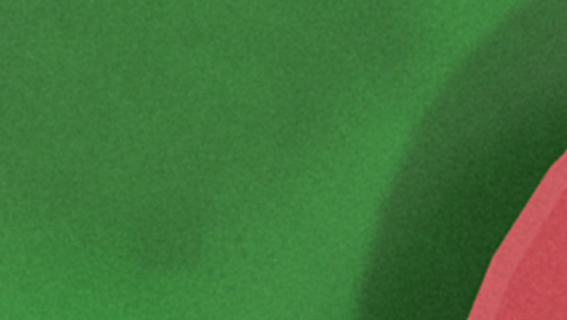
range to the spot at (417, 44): 0.134m.
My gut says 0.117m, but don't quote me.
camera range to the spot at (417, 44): 0.134m.
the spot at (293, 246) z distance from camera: 0.123m.
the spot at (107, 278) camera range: 0.116m.
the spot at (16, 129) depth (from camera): 0.117m.
